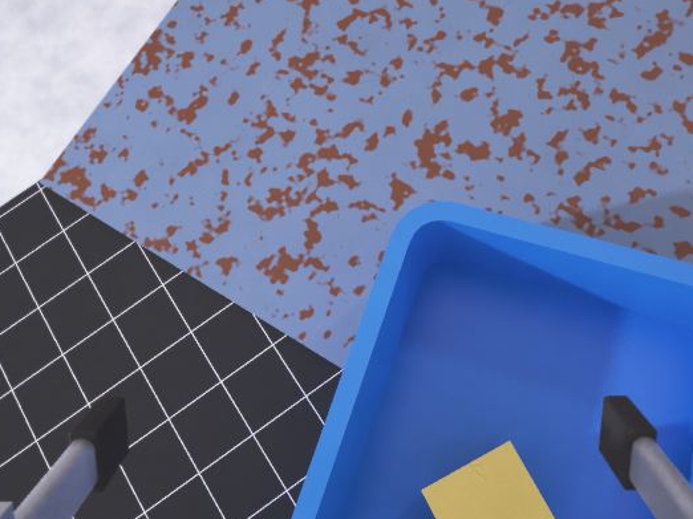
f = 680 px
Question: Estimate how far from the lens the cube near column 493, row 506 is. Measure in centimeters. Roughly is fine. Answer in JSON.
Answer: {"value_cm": 23}

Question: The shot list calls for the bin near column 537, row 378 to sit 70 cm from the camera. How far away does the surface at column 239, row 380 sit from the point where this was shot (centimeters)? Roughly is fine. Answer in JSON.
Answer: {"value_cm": 30}

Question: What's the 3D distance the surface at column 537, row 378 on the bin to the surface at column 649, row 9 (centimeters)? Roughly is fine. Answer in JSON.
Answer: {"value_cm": 18}

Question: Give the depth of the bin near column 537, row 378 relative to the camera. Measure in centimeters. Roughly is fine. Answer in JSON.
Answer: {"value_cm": 27}

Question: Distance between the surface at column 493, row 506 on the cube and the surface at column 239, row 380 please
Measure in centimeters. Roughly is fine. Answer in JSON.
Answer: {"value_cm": 12}

